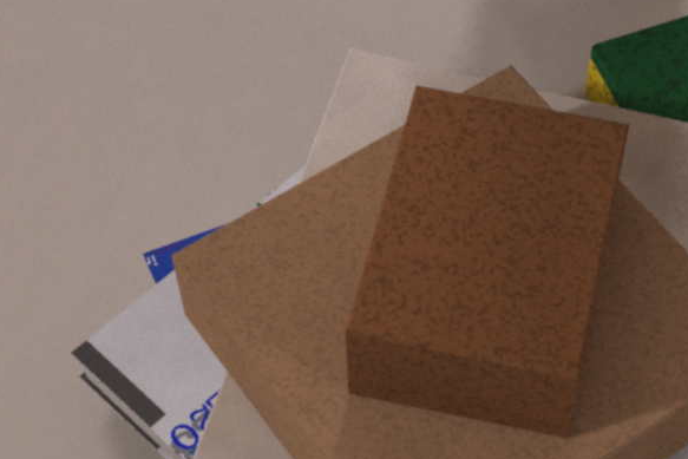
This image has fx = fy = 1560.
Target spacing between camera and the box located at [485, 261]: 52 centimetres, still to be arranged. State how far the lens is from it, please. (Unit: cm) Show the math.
Real span ≈ 8.3 cm
Edge pixels: (450, 413), (512, 103)
Apparent span = sqrt((512 - 450)^2 + (413 - 103)^2) = 316 px
Depth = focal length * real span / apparent span = 1560 * 8.3 / 316 = 41.0 cm
